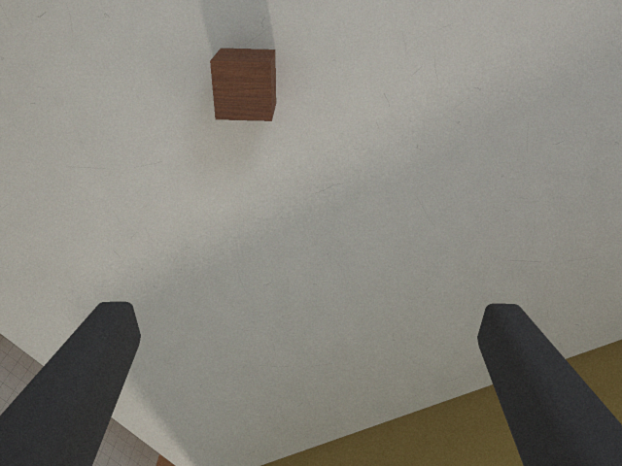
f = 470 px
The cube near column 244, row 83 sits 31.7 centimeters from the camera.
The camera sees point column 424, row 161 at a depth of 38.9 centimeters.
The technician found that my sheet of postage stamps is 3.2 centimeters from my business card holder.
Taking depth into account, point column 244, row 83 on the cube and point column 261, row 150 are 7.7 centimeters apart.
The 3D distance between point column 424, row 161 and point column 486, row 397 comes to 38.8 centimeters.
